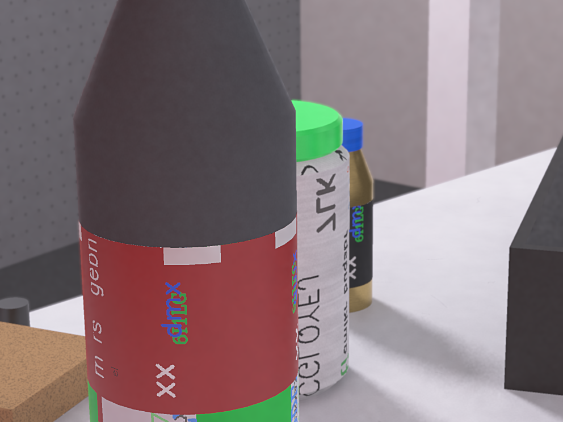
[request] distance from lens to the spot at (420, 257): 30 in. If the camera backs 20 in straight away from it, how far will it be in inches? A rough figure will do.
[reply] It works out to 50 in.
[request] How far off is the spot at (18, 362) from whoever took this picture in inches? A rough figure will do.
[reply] 23 in.
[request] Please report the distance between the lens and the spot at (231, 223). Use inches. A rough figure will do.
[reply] The depth is 15 in.
